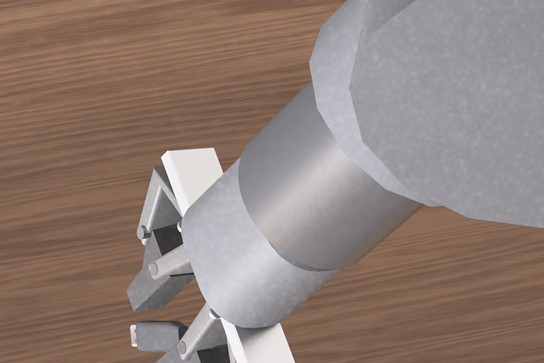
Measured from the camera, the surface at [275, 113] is 2.398 m away.
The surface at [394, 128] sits 0.694 m from the camera.
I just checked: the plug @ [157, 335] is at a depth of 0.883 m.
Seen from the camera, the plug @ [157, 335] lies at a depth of 0.883 m.
